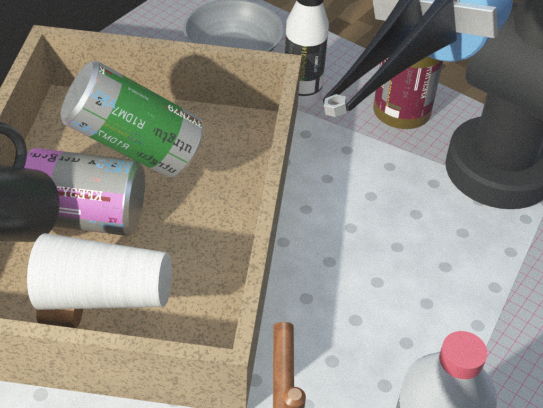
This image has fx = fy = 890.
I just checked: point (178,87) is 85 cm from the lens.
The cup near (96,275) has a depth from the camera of 62 cm.
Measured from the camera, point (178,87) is 85 cm away.
